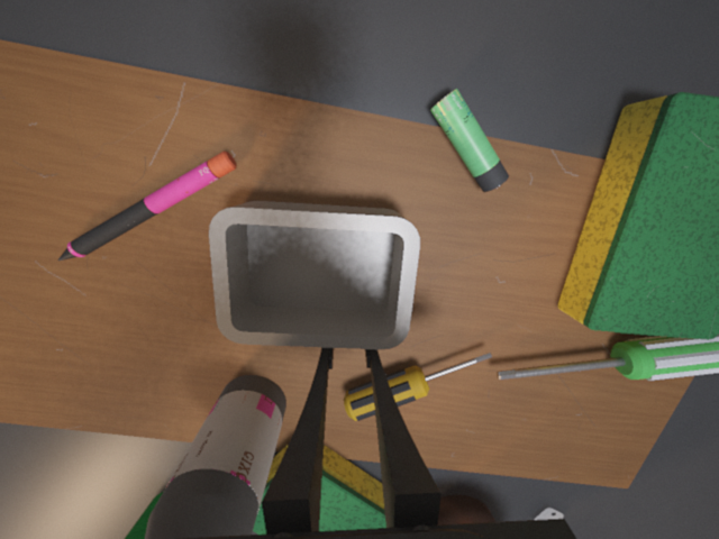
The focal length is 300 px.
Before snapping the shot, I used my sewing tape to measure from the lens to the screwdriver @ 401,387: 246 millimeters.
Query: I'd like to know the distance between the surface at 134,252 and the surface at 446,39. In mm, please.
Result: roughly 266 millimeters
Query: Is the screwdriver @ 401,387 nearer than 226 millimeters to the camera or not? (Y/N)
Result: N
